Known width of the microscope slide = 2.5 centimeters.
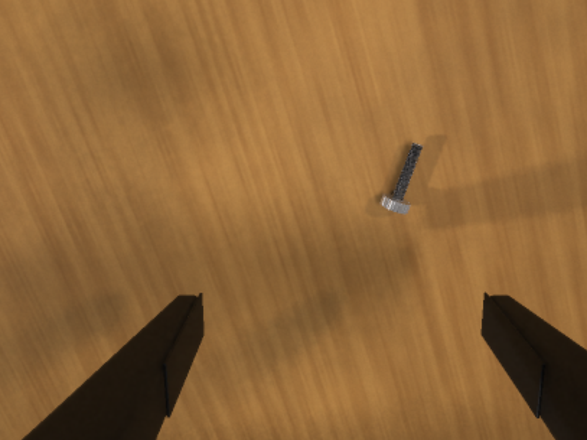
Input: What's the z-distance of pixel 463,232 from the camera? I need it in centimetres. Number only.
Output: 21.2
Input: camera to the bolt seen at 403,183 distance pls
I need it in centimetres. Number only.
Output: 19.7
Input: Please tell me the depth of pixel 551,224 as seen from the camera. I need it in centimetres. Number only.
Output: 21.1
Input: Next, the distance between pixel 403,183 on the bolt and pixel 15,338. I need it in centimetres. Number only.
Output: 18.3
